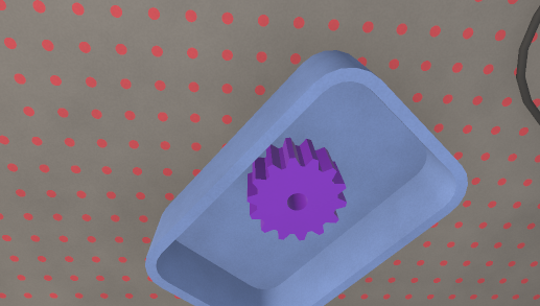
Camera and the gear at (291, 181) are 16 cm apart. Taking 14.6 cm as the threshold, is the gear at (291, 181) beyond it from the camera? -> yes
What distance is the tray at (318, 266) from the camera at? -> 20.2 cm
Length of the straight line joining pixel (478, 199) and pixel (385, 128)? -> 7.9 cm
